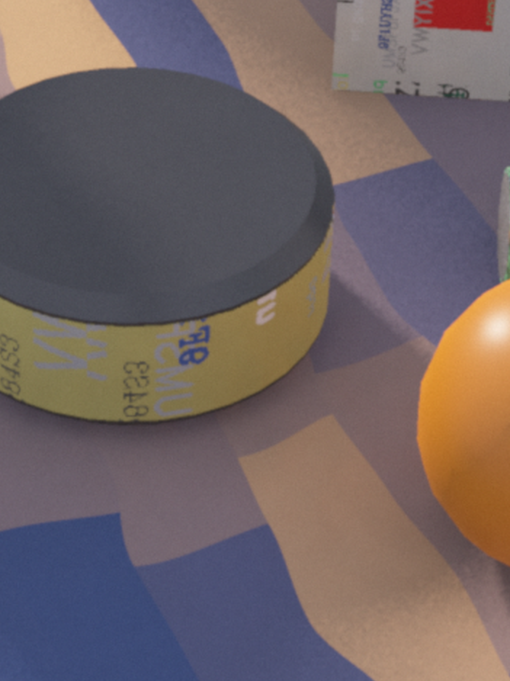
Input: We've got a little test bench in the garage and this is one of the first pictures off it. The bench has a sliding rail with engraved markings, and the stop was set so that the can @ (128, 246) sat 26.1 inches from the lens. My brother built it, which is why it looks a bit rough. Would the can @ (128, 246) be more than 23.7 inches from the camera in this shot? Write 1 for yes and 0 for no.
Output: 1
